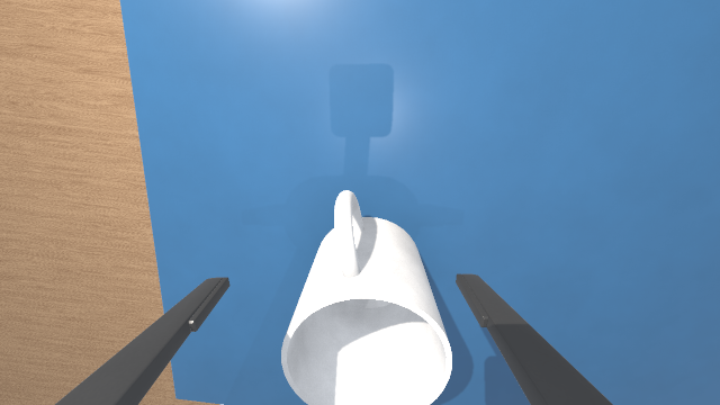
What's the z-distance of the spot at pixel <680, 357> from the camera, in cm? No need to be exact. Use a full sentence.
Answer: Measured from the camera, the spot at pixel <680, 357> is 25 cm away.
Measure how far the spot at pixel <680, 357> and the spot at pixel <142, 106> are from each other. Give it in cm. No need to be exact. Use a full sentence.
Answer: Measured point to point, the spot at pixel <680, 357> and the spot at pixel <142, 106> are 50 cm apart.
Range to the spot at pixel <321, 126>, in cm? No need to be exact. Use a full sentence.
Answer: The range from the camera to the spot at pixel <321, 126> is 20 cm.
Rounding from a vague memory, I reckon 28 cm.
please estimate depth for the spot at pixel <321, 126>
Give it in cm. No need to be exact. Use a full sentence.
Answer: The scene depth at the spot at pixel <321, 126> is 20 cm.
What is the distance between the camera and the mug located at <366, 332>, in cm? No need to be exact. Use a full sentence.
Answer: The range from the camera to the mug located at <366, 332> is 22 cm.
